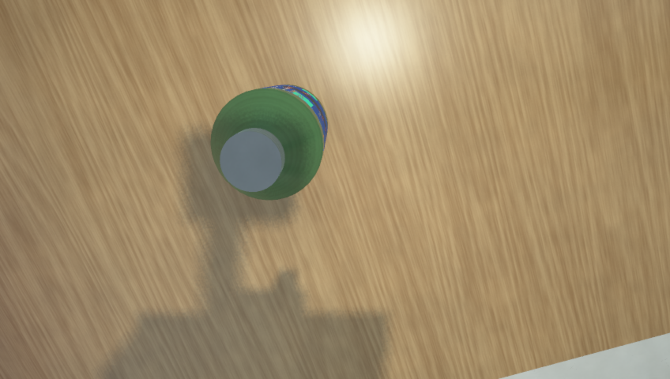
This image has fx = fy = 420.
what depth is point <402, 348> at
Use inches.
16.1 in
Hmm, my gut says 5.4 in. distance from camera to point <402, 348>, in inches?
16.1 in
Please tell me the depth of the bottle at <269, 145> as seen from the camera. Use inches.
8 in
